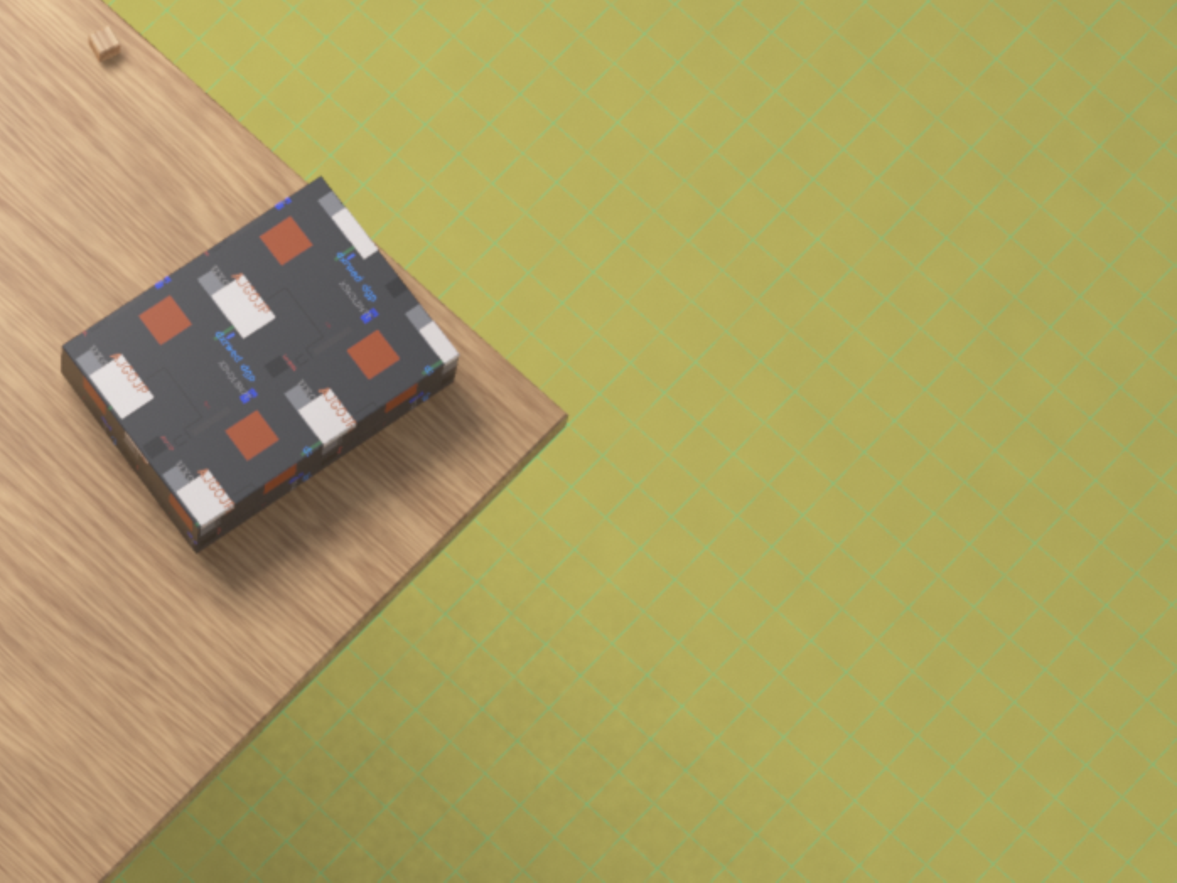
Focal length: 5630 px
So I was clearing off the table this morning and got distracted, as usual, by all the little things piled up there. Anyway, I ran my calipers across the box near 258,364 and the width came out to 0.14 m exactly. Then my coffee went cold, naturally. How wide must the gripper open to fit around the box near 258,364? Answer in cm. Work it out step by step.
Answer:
Physical size ~ 14.0 cm (from the question)
Answer: 14.0 cm
